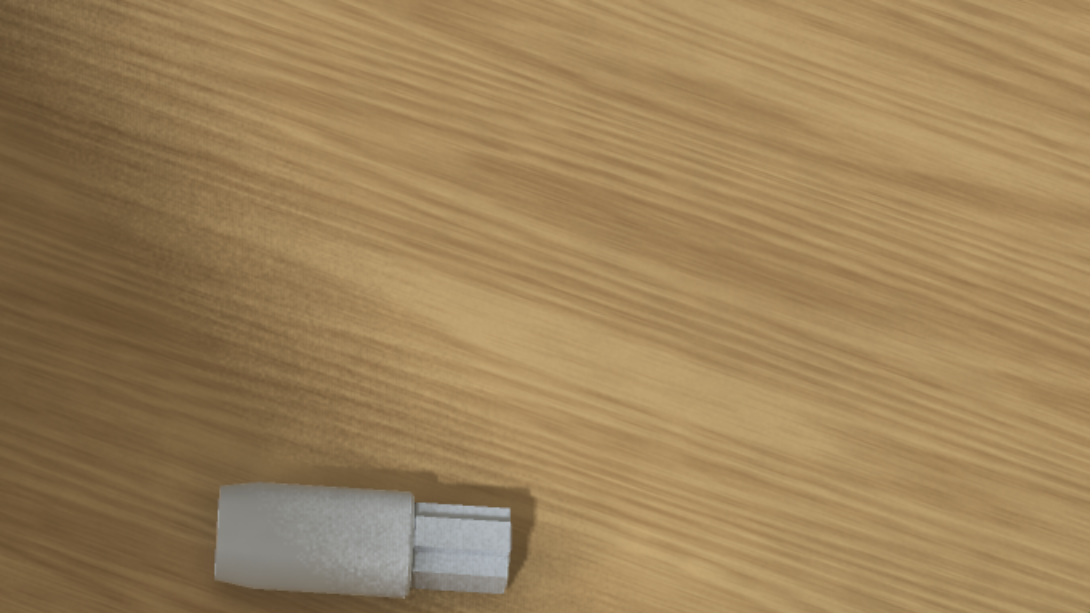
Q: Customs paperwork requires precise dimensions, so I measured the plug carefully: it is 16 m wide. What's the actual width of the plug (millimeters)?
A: That 16 m doesn't fit this picture. I'd estimate 16 millimetres.
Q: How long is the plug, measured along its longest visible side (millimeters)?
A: about 45 millimetres
